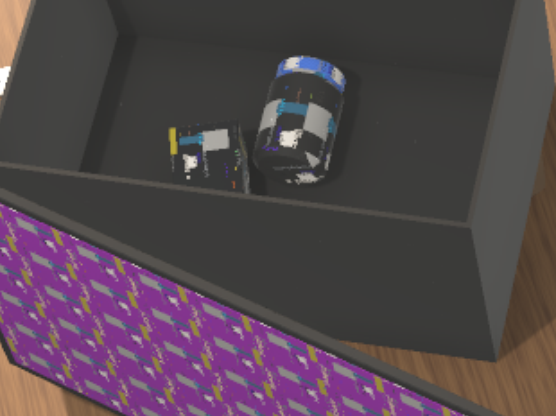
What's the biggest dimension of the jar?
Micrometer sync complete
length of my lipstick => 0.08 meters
0.11 meters
